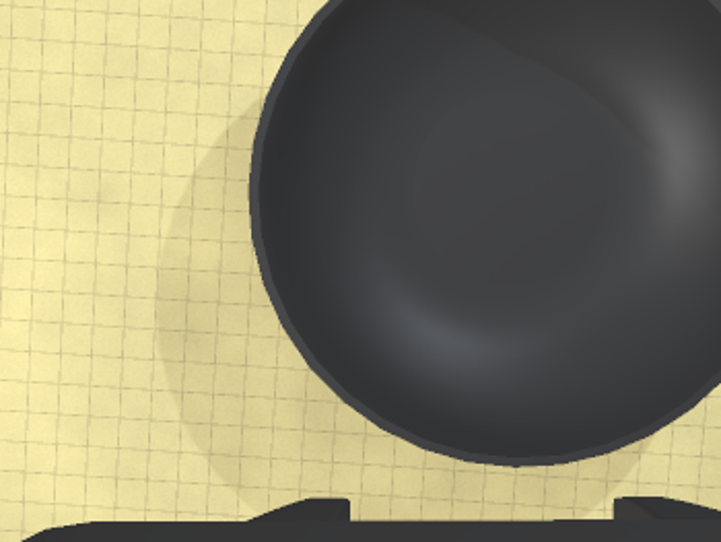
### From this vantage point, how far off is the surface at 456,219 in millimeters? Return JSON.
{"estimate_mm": 336}

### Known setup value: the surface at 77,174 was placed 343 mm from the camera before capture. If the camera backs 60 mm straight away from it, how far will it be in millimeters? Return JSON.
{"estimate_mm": 403}

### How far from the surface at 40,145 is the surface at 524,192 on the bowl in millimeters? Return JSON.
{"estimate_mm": 163}

